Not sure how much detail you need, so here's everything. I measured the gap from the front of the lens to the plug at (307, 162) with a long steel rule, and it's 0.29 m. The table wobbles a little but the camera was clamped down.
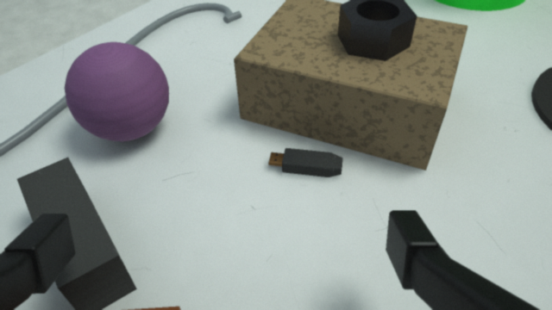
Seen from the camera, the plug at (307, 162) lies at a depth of 0.29 m.
